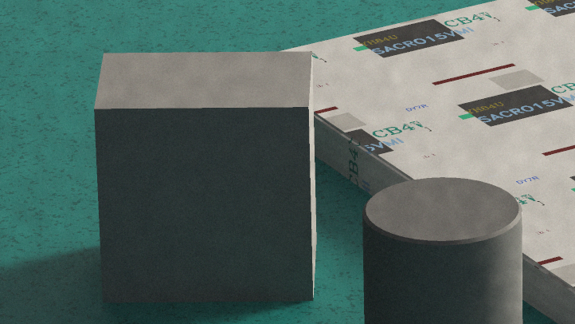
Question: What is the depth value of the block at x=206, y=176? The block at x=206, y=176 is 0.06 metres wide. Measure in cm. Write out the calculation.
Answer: Actual size ≈ 6.0 cm (from the question)
Opposite edges: (97, 178), (314, 175)
Apparent size = √((314 - 97)² + (178 - 175)²) = 217 px
Focal length ≈ 4520 px
Distance = focal length · actual size / apparent size = 4520 · 6.0 / 217 = 125.0 cm
